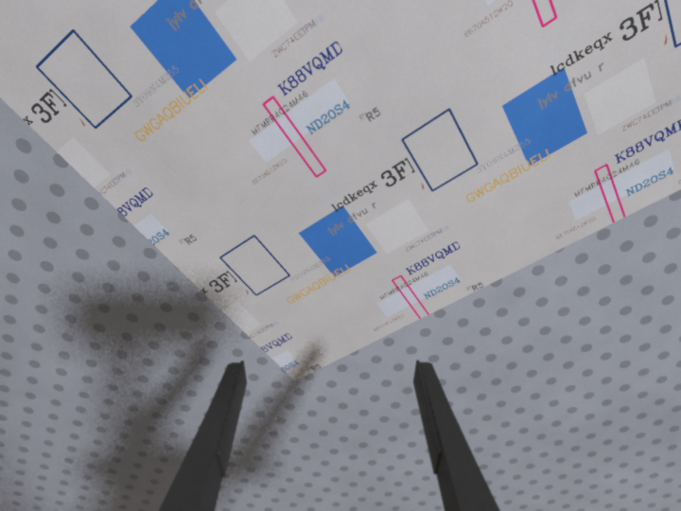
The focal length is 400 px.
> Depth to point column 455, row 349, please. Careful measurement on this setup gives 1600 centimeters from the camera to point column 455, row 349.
I think there's been a mix-up: it looks like 20.6 centimeters, not 1600 centimeters.
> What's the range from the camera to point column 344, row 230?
It's 17.1 centimeters away.
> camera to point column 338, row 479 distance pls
26.4 centimeters.
